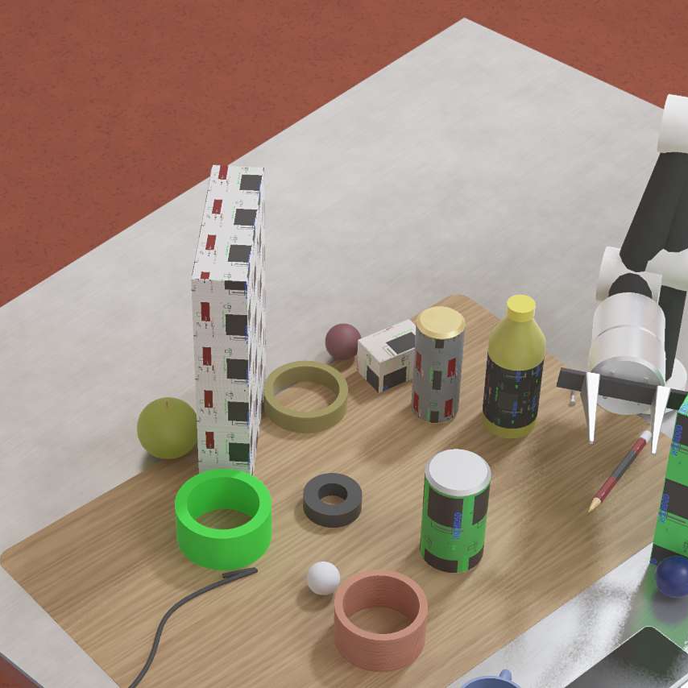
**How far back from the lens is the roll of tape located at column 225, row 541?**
1.98 m

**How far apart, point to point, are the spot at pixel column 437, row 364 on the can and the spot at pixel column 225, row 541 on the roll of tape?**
0.32 m

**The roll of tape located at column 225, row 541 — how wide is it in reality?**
0.1 m

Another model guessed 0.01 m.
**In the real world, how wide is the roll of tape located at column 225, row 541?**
0.1 m

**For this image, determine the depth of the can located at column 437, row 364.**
2.1 m

